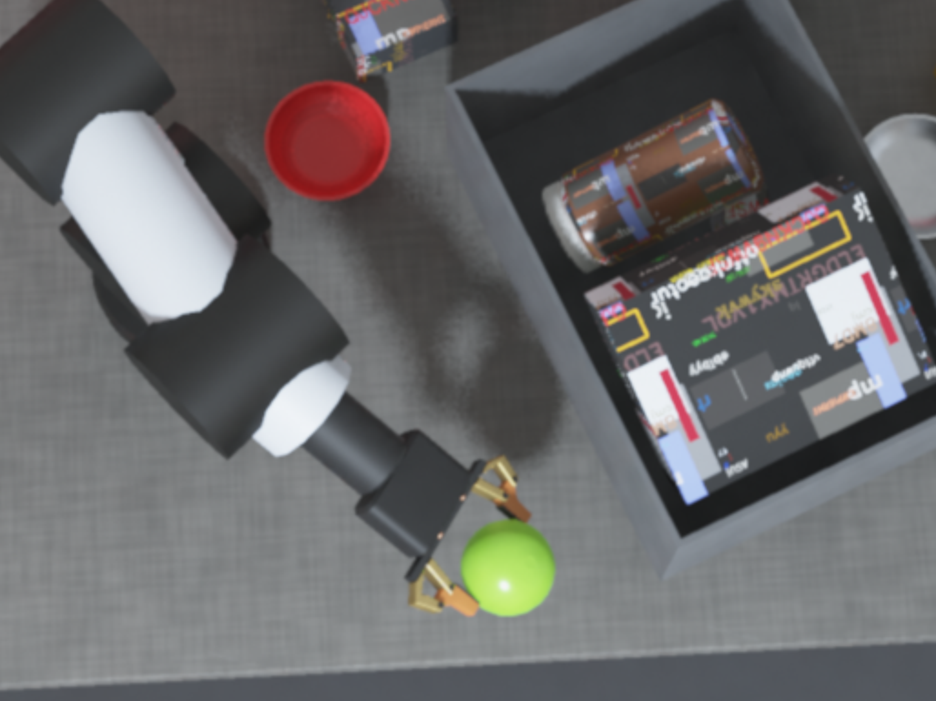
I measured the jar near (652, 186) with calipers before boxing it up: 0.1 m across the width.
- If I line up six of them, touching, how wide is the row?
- That would be 0.6 m.
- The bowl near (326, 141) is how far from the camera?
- 2.73 m from the camera.
